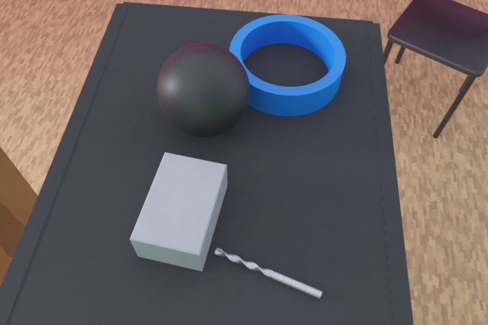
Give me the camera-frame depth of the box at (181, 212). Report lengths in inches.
10.5 inches
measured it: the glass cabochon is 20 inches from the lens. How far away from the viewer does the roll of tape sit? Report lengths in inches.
15.2 inches
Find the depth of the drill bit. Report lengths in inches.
10.7 inches
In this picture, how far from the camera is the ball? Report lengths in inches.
11.1 inches
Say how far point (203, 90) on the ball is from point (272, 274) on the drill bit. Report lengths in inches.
4.9 inches
